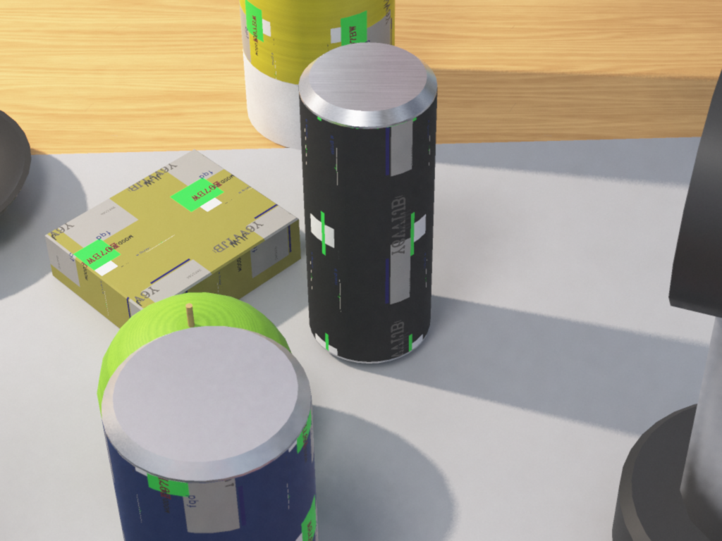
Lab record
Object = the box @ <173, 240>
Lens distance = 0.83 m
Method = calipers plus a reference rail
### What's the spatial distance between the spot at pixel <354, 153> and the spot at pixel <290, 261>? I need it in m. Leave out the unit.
0.164

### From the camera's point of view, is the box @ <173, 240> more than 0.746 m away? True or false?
true

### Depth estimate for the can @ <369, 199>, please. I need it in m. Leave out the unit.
0.723

